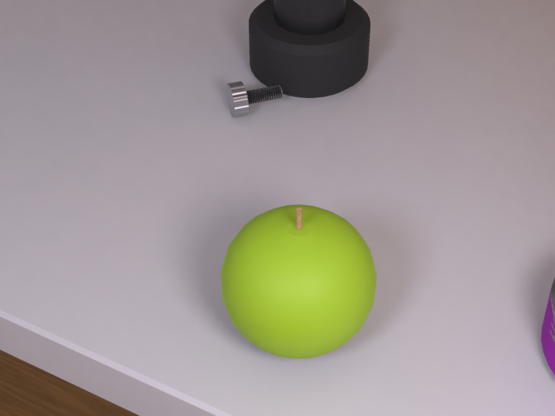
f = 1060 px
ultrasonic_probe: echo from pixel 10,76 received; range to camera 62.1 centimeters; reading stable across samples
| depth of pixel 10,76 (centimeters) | 62.1 |
